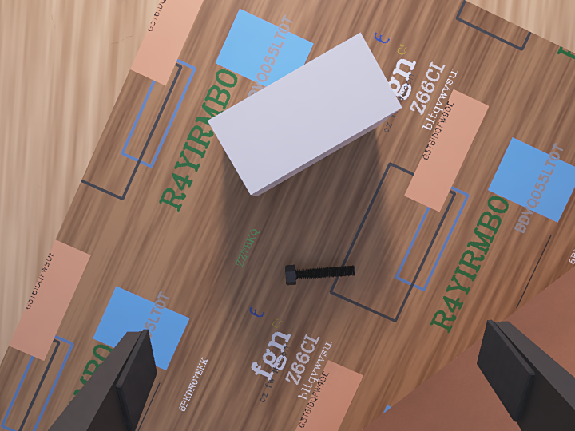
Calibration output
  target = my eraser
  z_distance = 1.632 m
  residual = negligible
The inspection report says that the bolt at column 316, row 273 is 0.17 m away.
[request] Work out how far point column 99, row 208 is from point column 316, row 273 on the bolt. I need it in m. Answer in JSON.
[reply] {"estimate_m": 0.105}
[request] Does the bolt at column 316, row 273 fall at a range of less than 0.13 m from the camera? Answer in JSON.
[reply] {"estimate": false}
